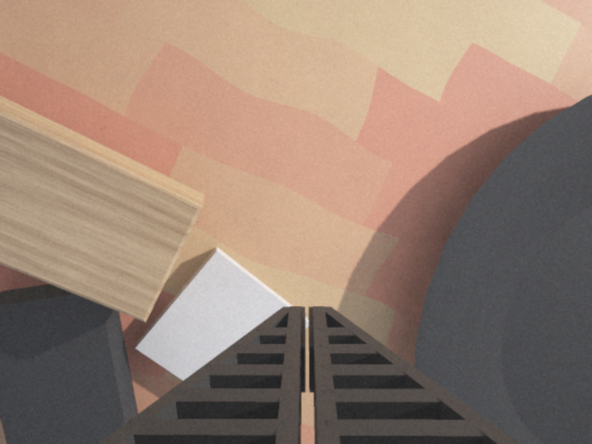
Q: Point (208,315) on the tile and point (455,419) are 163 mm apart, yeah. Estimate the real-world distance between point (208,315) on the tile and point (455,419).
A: 163 mm
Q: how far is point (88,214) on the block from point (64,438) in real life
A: 114 mm
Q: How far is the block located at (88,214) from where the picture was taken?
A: 170 mm
